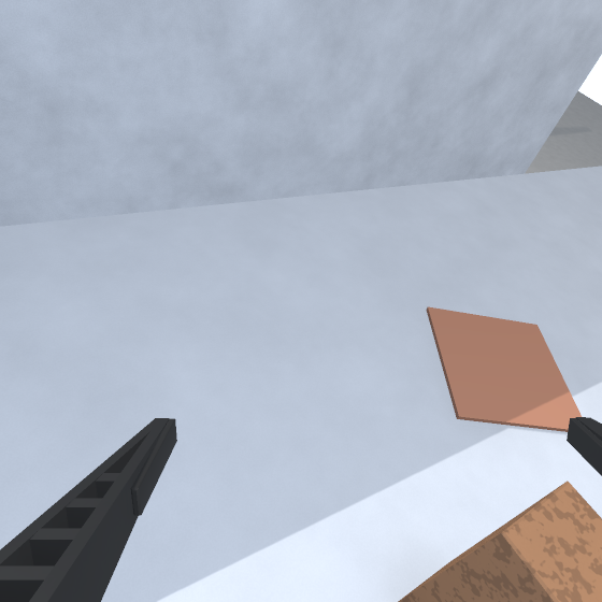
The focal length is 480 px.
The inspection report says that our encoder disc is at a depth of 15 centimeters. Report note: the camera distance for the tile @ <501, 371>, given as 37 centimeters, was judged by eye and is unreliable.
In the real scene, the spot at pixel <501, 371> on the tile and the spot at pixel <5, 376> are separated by 30 centimeters, point to point.
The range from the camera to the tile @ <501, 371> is 33 centimeters.
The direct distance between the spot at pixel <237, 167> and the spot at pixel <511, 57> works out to 36 centimeters.
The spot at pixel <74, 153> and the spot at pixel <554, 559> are 43 centimeters apart.
